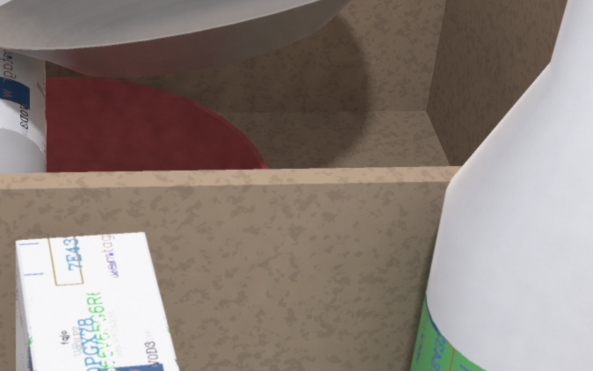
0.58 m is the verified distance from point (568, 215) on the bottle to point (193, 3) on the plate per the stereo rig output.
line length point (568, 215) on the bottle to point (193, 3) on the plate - 0.58 m
